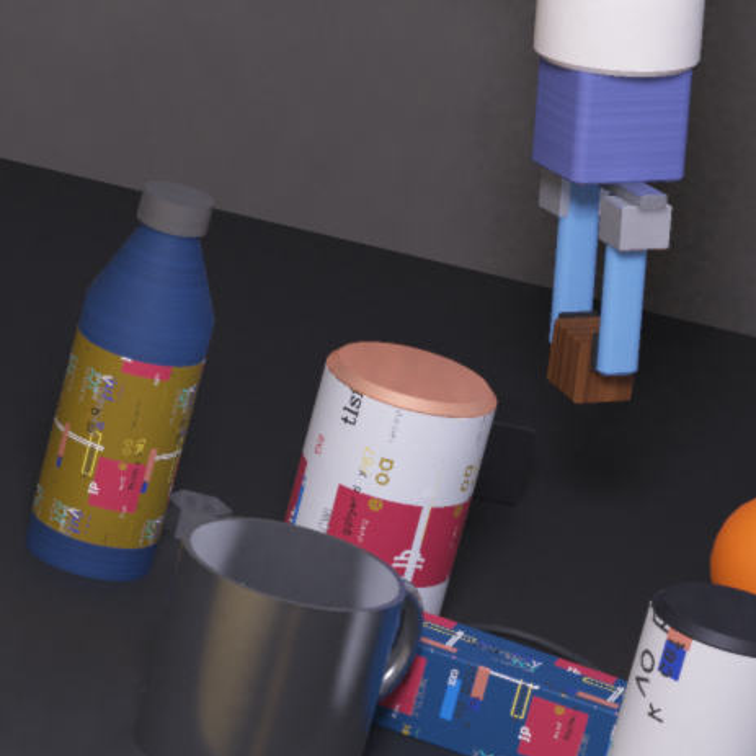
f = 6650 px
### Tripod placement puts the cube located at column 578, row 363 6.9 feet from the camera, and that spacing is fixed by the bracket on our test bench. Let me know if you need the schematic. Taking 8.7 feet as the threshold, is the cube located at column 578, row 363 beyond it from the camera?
no

